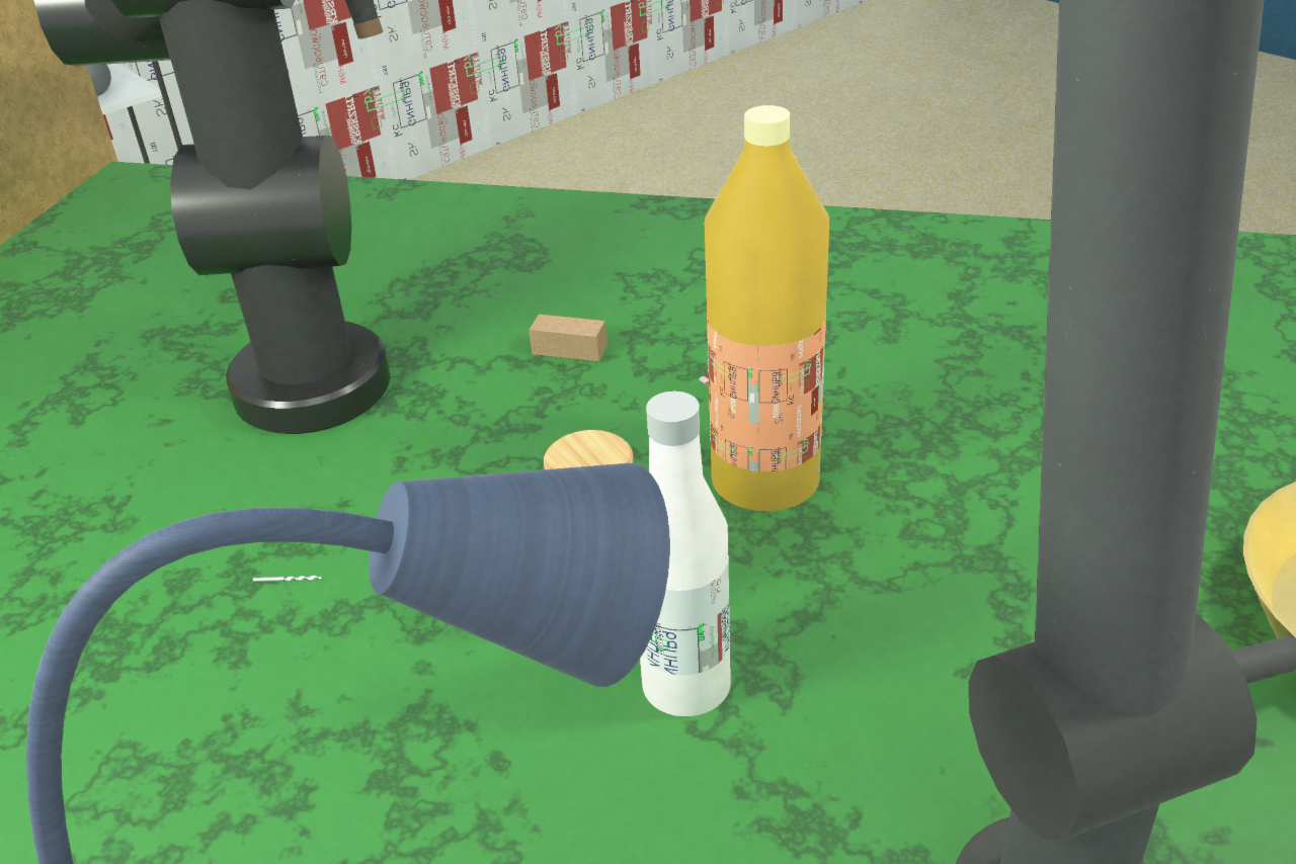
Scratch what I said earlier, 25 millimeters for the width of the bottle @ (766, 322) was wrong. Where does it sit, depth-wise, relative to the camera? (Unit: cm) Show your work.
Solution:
True span ≈ 8.5 cm
Edges: (707, 308), (825, 308)
Apparent span = 825 − 707 = 118 px
Focal length ≈ 1260 px
Distance = focal length × true span ÷ apparent span = 1260 × 8.5 ÷ 118 = 90.8 cm
